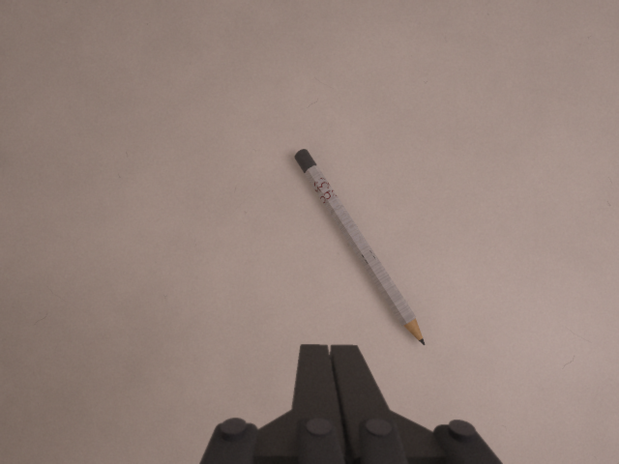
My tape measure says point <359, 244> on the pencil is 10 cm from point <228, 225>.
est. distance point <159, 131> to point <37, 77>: 12 cm
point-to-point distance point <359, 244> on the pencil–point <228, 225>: 10 cm
